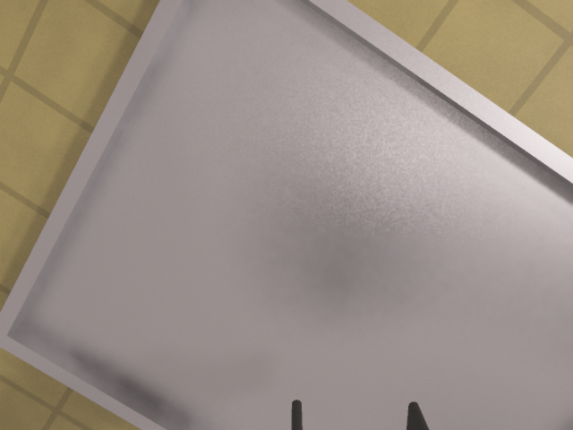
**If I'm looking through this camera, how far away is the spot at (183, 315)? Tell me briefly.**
Roughly 0.215 m from the viewpoint.

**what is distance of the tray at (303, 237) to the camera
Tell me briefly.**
Depth: 0.201 m.

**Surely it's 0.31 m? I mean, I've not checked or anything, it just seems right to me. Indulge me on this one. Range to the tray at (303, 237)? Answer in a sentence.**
The camera is 0.201 m from the tray at (303, 237).

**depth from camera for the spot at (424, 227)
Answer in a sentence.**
The spot at (424, 227) sits about 0.196 m away.

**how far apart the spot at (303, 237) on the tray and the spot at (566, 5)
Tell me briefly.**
Roughly 0.149 m.

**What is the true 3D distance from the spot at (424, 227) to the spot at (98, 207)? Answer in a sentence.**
The distance is about 0.158 m.

